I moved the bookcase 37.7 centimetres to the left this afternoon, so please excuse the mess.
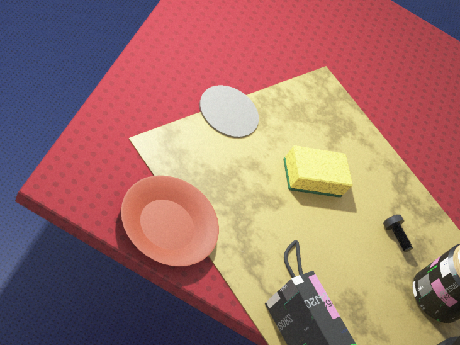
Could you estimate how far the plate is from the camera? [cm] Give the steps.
Actual size ≈ 14.0 cm
Edges: (133, 184), (205, 256)
Size in pixels = √((205 − 133)² + (256 − 184)²) = 102 px
Focal length ≈ 760 px
Depth = focal length × actual size / size in pixels = 760 × 14.0 / 102 = 104.3 cm
